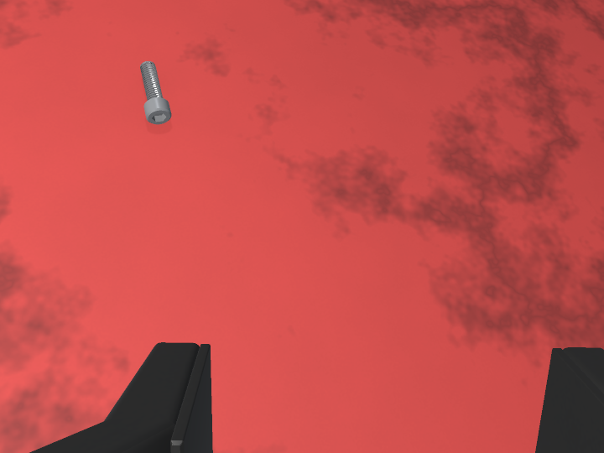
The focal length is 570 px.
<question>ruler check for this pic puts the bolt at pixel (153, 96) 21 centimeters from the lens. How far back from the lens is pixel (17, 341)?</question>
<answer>16.7 centimeters</answer>
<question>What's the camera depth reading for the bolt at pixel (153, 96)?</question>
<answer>21 centimeters</answer>
